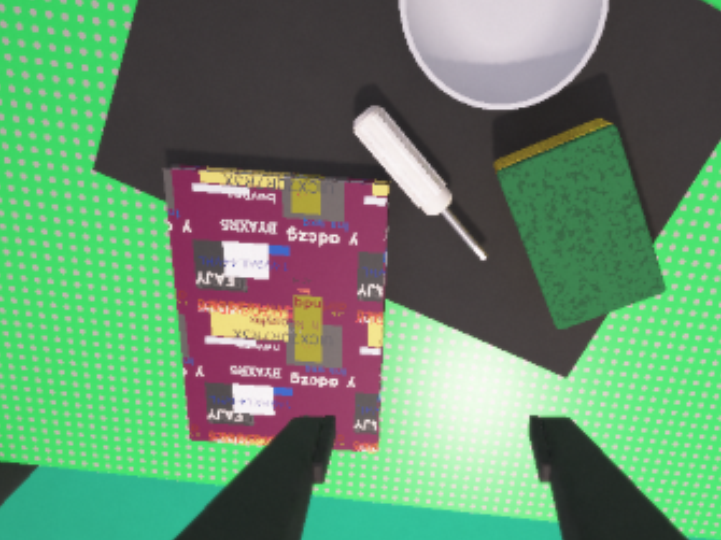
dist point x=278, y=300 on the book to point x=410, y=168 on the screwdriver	12.5 cm
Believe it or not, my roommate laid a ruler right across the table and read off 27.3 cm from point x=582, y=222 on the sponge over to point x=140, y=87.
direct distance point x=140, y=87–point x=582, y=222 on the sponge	27.3 cm
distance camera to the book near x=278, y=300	41.1 cm
